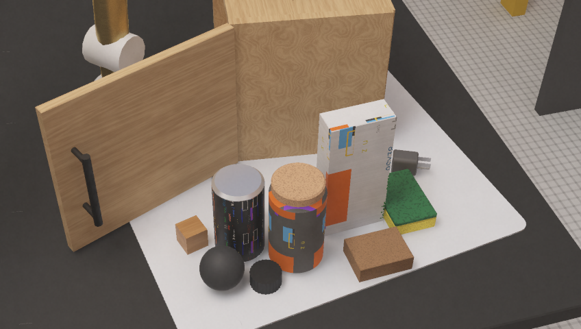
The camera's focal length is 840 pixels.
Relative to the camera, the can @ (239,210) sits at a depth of 1.03 meters.
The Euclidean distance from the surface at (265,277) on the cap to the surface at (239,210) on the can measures 0.096 meters.
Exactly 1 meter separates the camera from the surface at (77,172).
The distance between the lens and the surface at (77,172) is 1 meter.
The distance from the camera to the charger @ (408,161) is 1.171 meters.
